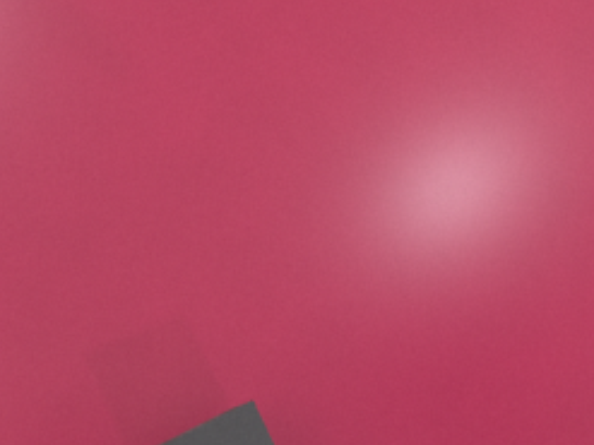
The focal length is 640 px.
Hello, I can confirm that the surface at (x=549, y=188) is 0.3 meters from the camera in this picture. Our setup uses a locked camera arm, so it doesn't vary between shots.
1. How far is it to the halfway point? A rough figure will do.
0.15 meters.
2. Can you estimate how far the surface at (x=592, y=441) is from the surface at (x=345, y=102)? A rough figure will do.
0.18 meters.
